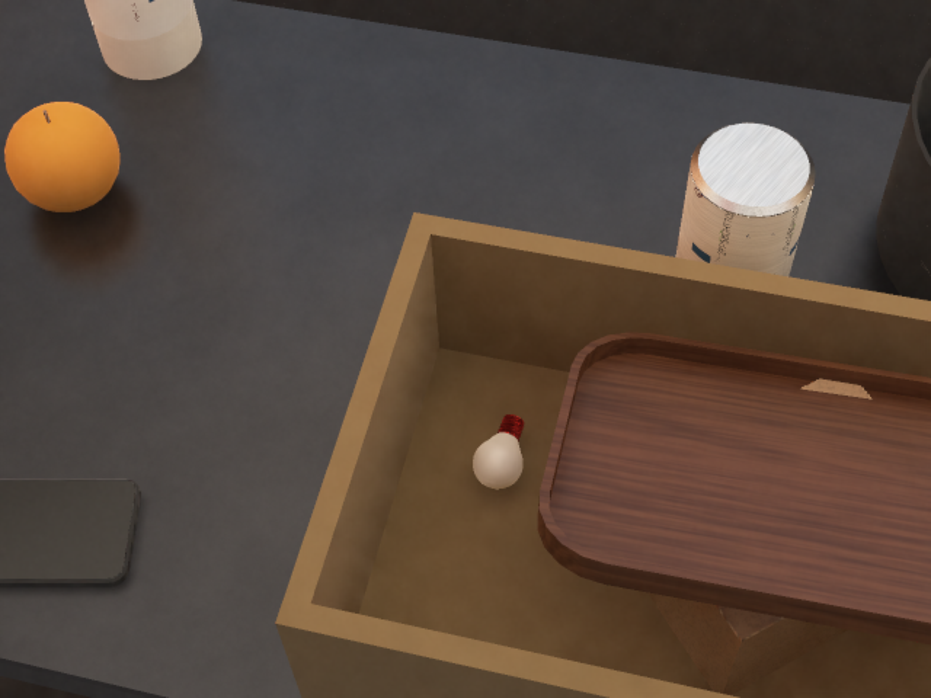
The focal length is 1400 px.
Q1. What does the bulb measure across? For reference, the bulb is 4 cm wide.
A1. 4 cm

